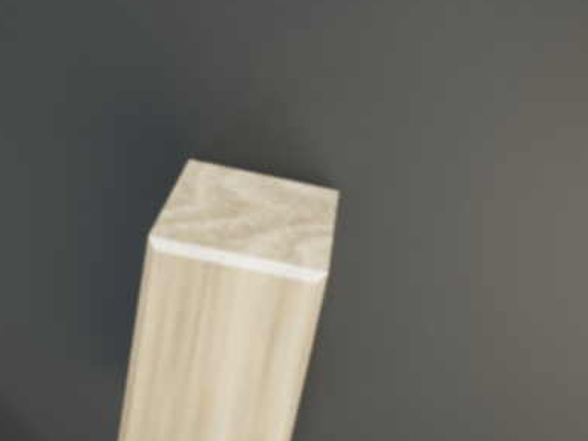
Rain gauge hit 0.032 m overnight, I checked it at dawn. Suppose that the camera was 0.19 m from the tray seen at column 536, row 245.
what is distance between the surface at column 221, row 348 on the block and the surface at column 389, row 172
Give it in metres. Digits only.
0.047
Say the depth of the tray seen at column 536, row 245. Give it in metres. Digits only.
0.19
